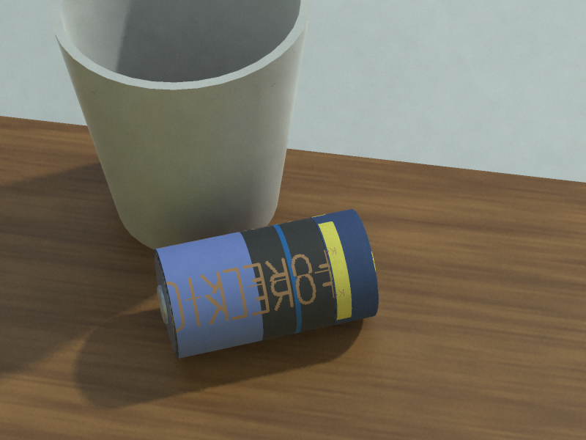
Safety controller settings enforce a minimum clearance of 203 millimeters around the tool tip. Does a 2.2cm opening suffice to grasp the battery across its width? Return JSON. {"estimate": false}
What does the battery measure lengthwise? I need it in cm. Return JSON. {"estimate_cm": 6.3}
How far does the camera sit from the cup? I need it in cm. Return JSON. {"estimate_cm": 45}
